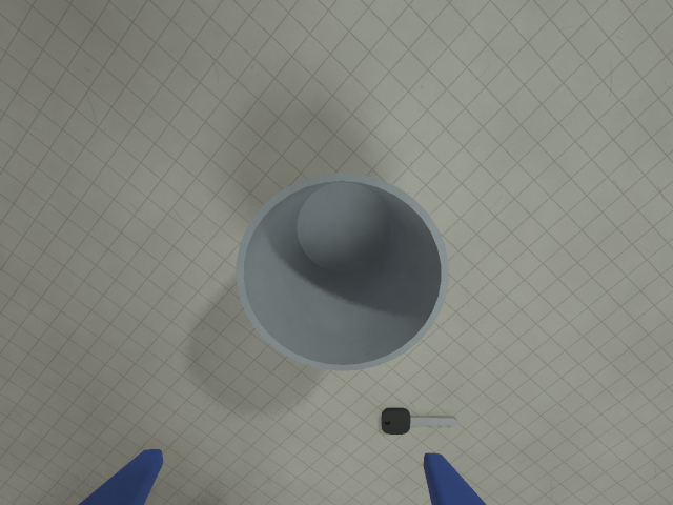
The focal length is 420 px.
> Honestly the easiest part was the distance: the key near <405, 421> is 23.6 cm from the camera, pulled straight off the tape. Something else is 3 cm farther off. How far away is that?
That comes to 26.6 cm.
